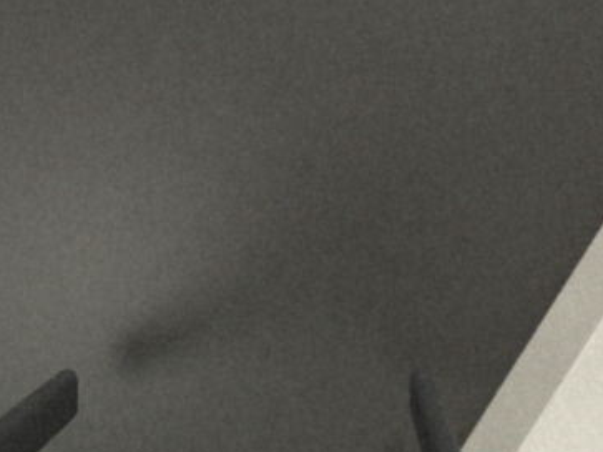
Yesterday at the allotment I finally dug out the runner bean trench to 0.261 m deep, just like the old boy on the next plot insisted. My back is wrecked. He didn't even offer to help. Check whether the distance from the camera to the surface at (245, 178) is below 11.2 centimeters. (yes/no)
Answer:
No.
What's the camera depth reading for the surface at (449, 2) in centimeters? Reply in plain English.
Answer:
Maybe 12.8 centimeters.
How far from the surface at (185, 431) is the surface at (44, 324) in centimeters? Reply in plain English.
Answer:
That's roughly 4.5 centimeters.
